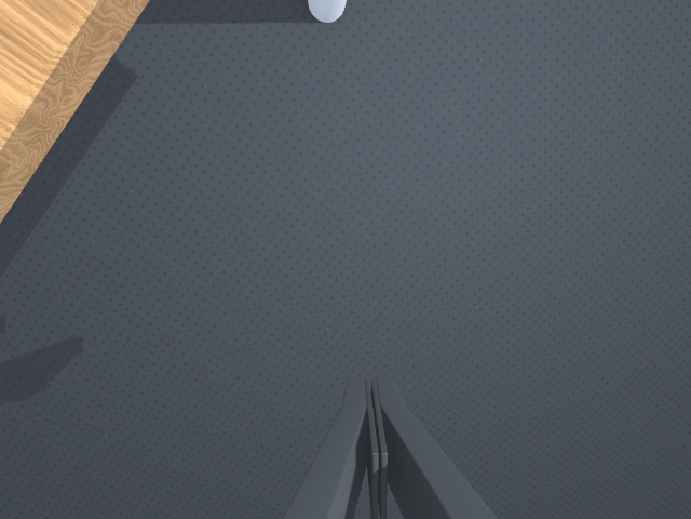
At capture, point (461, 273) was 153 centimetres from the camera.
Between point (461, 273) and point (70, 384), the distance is 154 centimetres.
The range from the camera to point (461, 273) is 153 centimetres.
